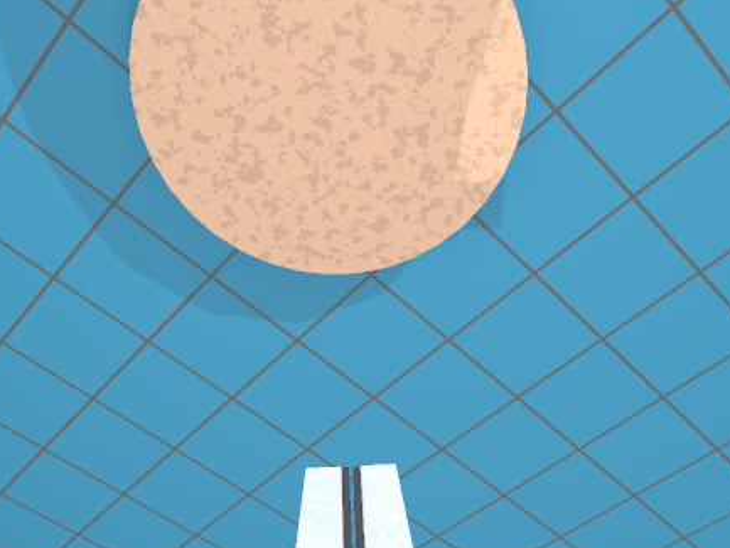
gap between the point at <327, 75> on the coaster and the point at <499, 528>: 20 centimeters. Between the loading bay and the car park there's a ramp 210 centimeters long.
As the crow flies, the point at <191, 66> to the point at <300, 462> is 15.4 centimeters.
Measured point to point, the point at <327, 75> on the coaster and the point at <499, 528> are 20 centimeters apart.
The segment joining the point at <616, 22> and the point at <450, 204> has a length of 6.4 centimeters.
